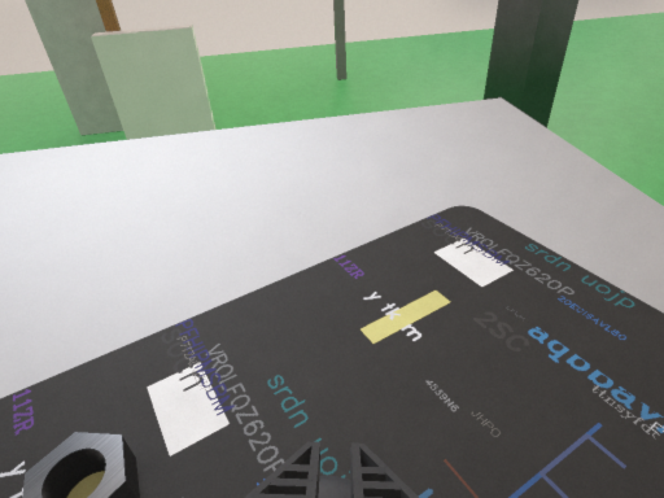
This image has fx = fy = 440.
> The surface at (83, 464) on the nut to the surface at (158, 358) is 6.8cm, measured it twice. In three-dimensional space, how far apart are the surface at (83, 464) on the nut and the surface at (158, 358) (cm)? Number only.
6.8
